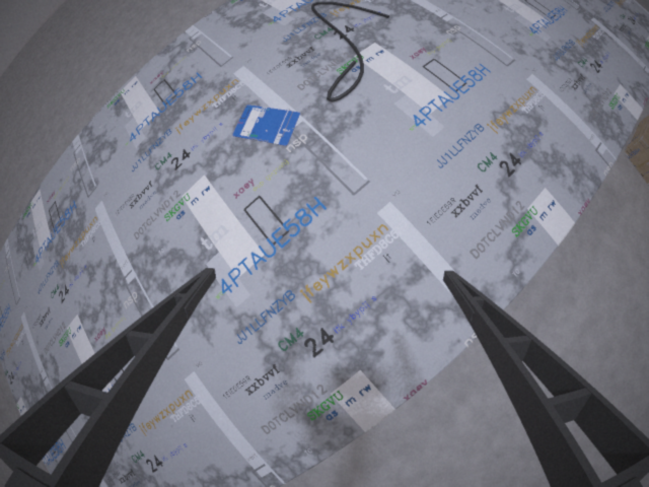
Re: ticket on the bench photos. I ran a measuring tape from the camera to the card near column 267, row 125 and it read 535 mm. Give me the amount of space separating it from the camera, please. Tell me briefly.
It's 535 mm away.
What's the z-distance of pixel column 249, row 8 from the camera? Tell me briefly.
622 mm.
